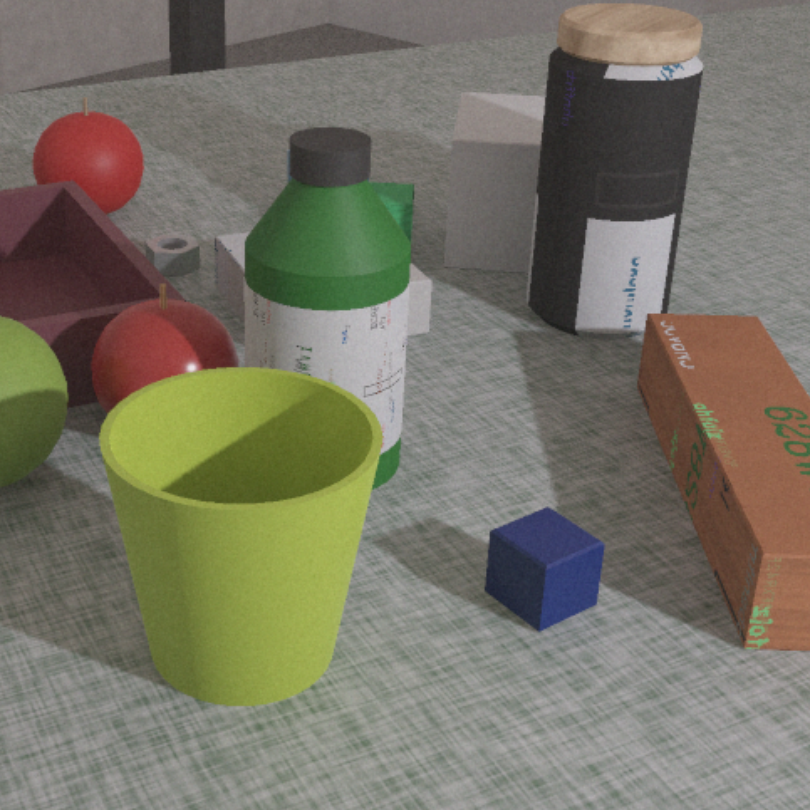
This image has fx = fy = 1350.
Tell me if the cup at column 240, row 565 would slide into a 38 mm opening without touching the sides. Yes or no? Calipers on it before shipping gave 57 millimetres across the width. no
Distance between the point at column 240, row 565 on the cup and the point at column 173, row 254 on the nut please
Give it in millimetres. 272
